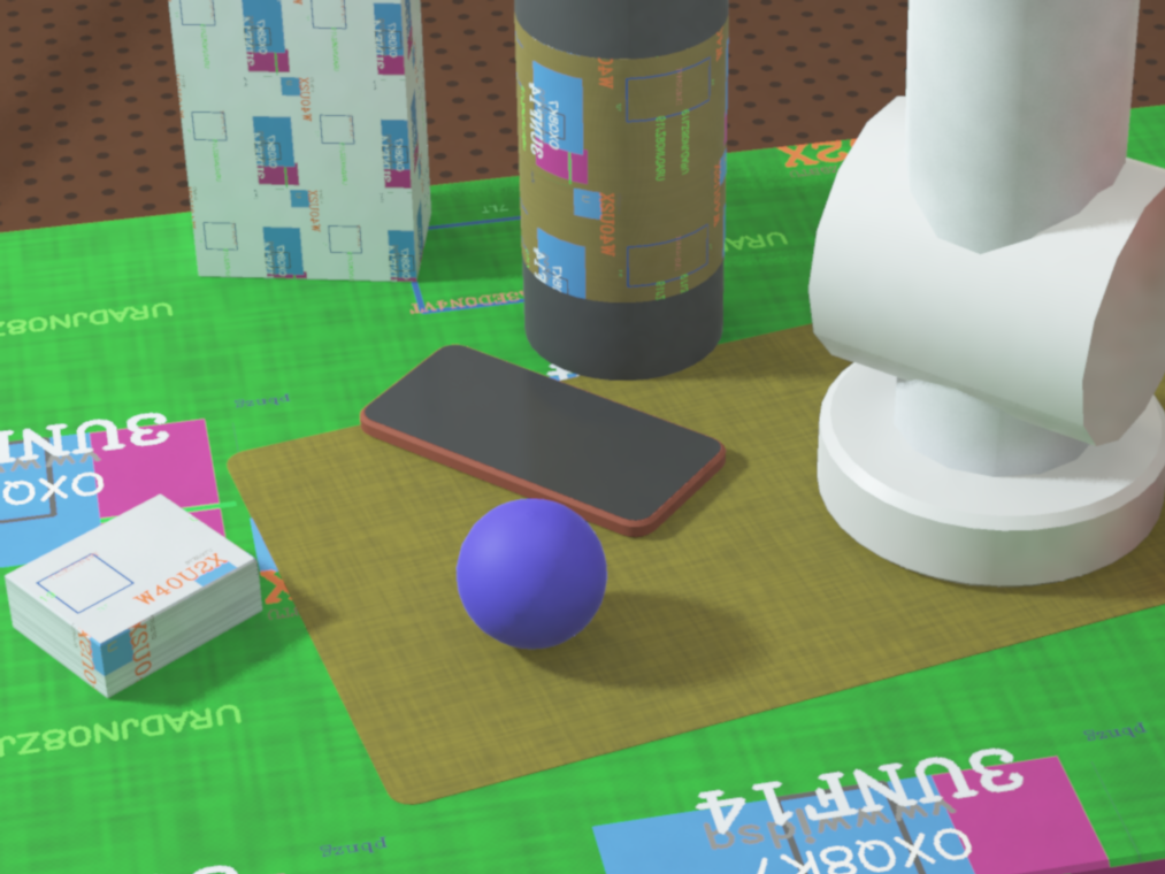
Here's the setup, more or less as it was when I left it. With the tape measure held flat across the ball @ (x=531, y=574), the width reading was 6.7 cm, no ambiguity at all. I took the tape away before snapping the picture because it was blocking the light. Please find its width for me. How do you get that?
Actual span = 6.7 cm (your figure)
Answer: 6.7 cm
